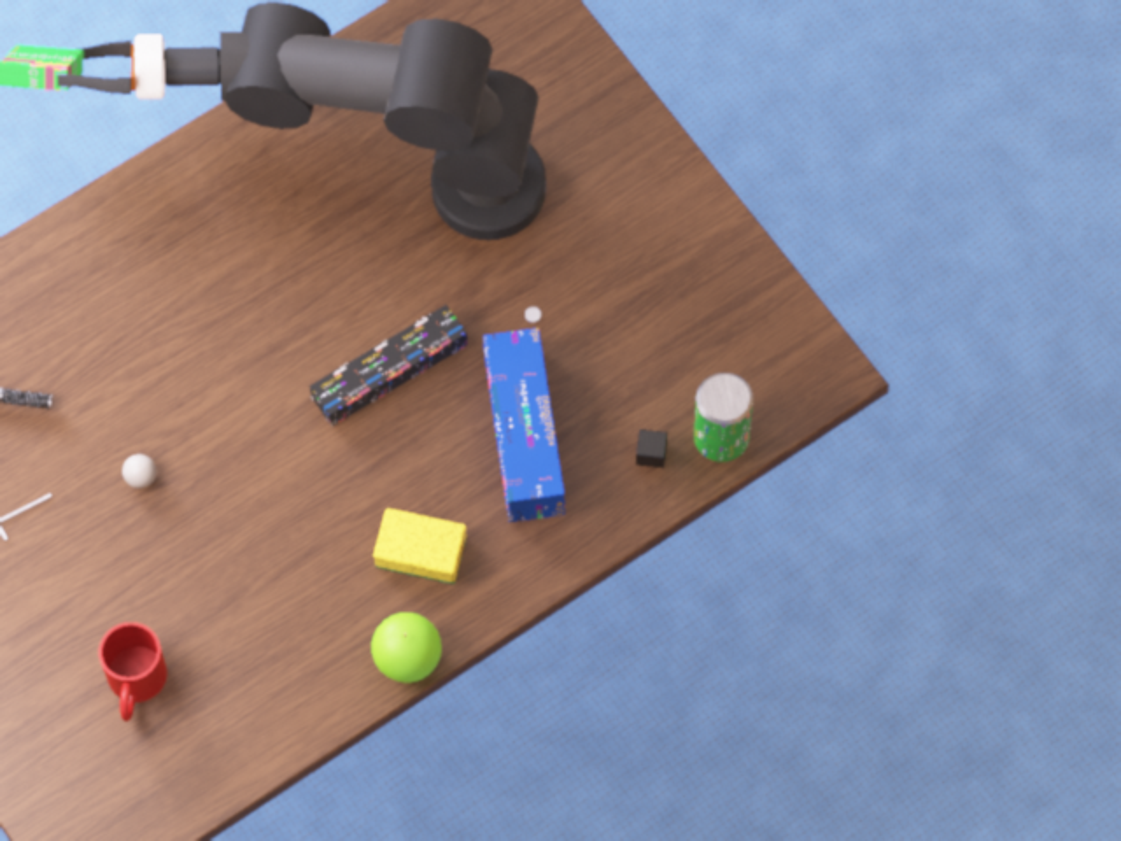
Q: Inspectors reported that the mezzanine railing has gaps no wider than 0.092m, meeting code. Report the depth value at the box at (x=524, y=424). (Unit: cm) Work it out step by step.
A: Physical size ≈ 6.6 cm
Opposite edges: (497, 429), (552, 421)
Apparent size = √((552 - 497)² + (429 - 421)²) = 56 px
Focal length ≈ 3810 px
Depth = focal length × physical size / apparent size = 3810 × 6.6 / 56 = 449.0 cm
